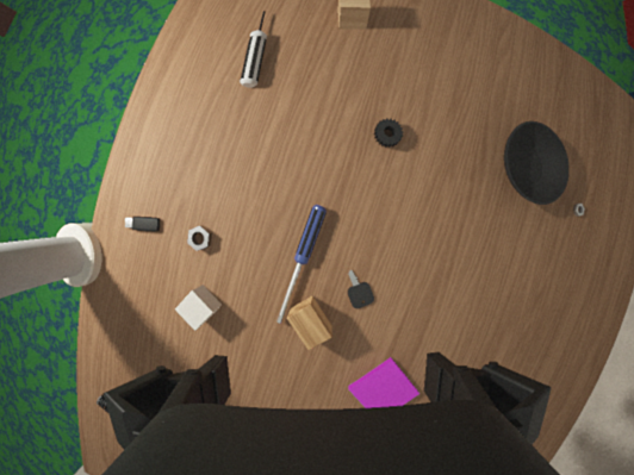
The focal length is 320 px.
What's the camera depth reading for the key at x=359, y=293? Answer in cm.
Its depth is about 36.6 cm.

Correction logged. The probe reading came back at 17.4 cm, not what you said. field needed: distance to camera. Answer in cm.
The depth is 17.4 cm.

